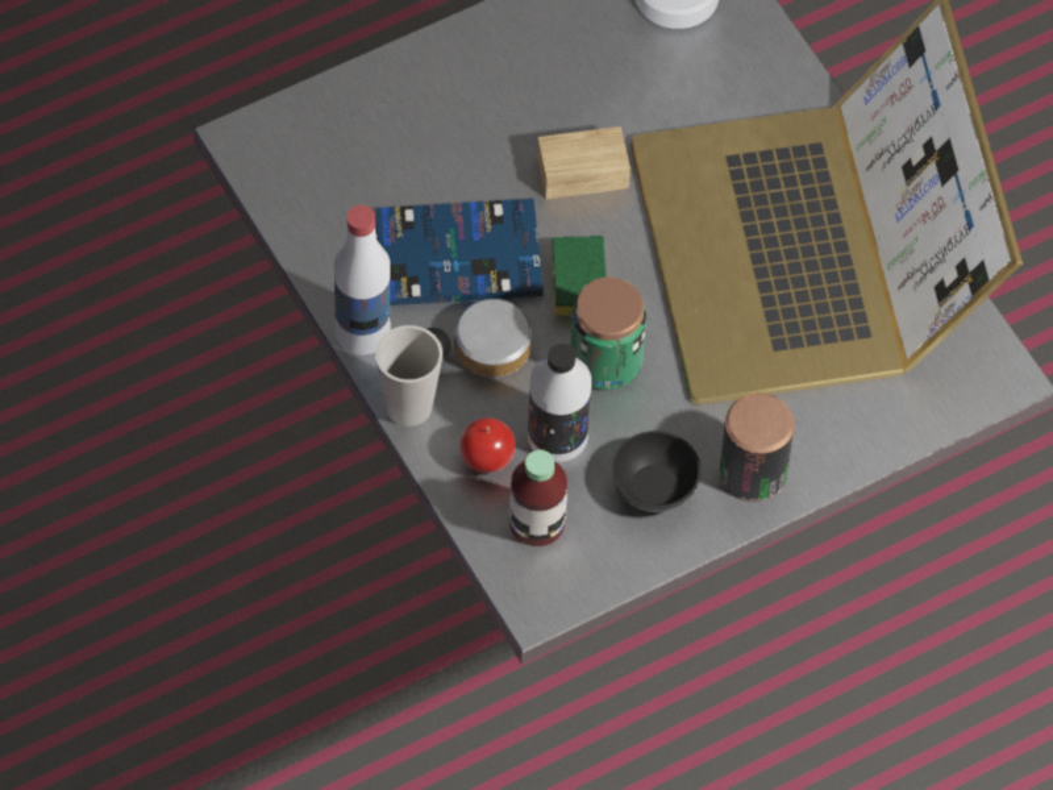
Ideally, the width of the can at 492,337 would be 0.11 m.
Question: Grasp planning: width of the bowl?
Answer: 0.1 m

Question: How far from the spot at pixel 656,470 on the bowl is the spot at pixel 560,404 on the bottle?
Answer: 0.16 m

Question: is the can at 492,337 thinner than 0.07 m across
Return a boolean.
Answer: false

